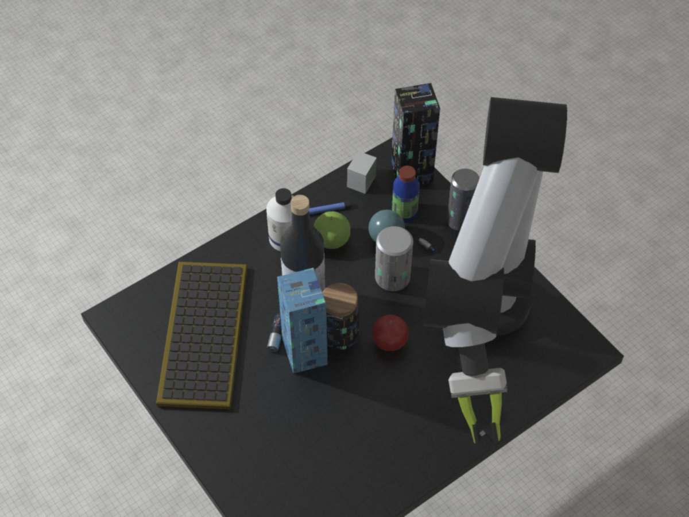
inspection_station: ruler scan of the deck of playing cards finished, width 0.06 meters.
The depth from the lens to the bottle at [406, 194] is 2.21 meters.
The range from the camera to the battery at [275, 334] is 2.11 meters.
